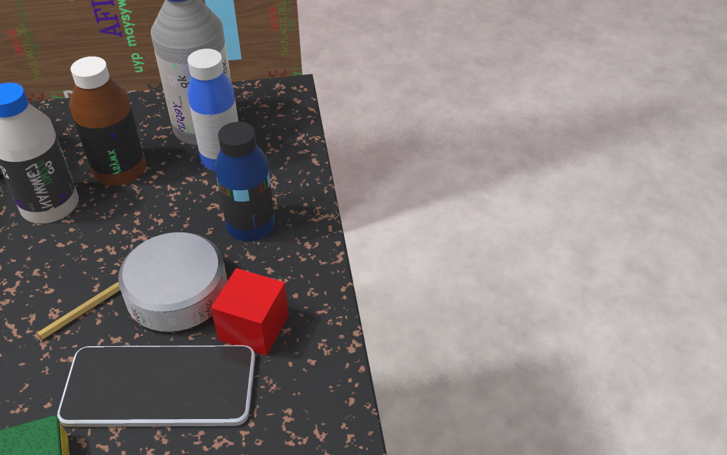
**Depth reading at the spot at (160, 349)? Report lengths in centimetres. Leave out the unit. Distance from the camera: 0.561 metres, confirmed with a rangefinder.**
56.1

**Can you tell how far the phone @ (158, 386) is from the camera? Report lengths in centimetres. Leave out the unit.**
54

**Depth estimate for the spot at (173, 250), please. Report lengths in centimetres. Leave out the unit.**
59.2

